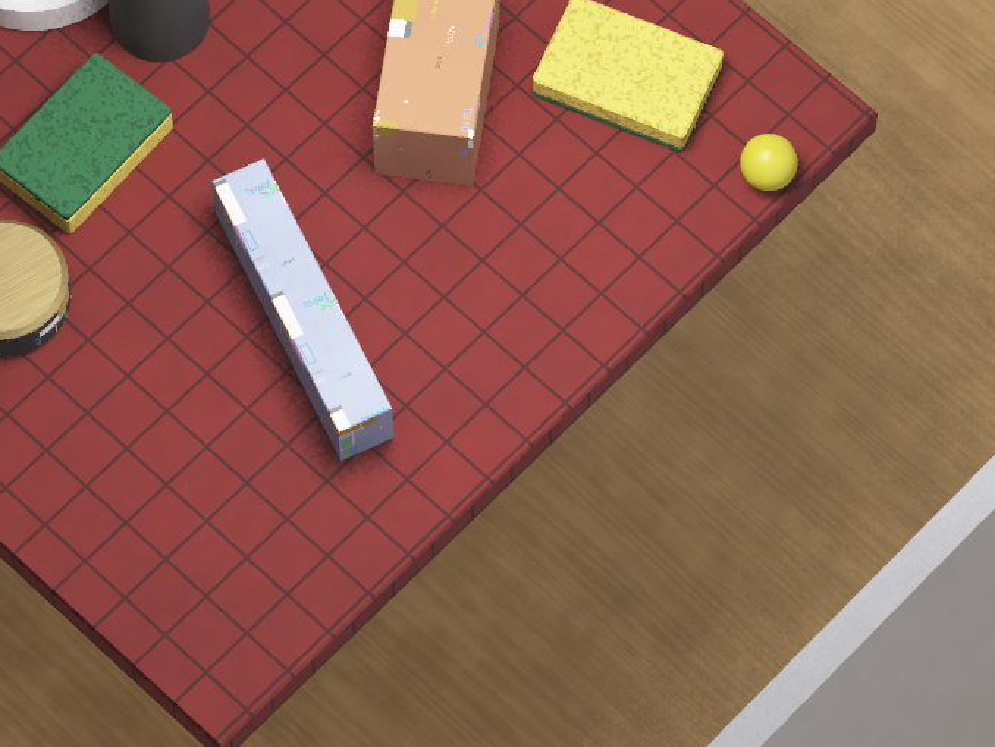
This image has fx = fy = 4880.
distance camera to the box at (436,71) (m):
3.16
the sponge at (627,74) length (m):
0.11
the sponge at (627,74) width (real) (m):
0.07
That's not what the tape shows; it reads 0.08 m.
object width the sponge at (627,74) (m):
0.08
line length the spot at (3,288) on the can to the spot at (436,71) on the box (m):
0.33
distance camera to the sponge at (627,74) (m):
3.45
